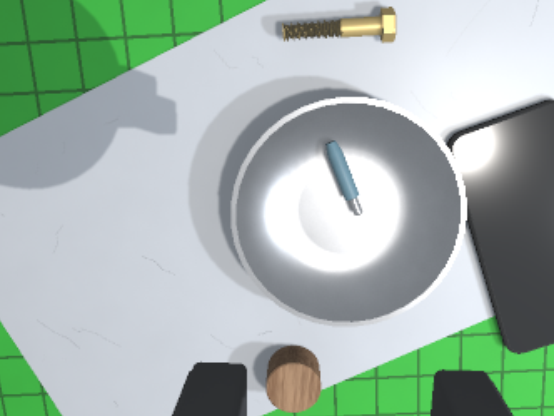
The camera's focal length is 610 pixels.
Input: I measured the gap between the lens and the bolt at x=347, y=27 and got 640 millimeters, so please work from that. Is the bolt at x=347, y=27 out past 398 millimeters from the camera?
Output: yes
